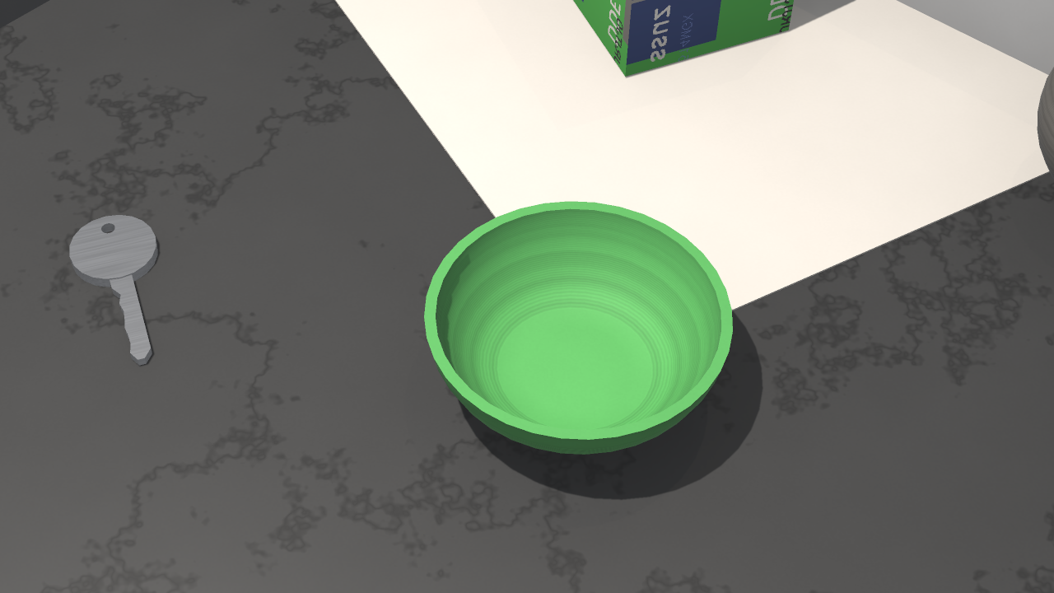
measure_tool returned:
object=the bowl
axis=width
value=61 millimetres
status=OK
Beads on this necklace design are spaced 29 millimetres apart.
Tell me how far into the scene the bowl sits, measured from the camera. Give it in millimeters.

361

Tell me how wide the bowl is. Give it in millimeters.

61

